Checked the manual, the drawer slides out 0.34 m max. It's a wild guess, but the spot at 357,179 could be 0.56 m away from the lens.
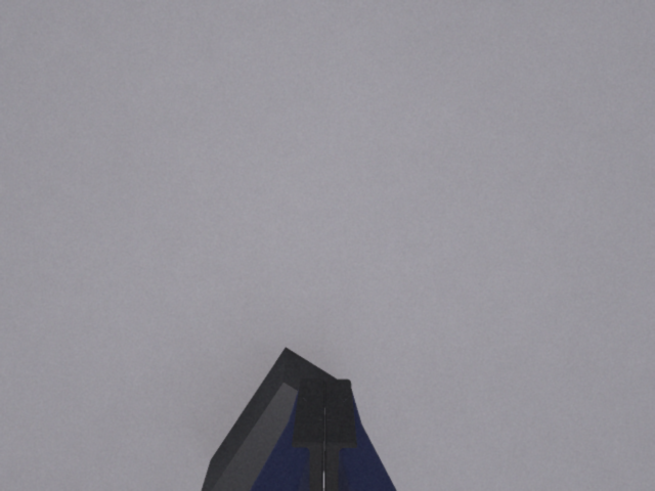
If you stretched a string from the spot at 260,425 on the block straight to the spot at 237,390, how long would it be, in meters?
About 0.045 m
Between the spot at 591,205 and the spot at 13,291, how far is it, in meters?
About 0.243 m
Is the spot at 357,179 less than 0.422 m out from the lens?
Yes
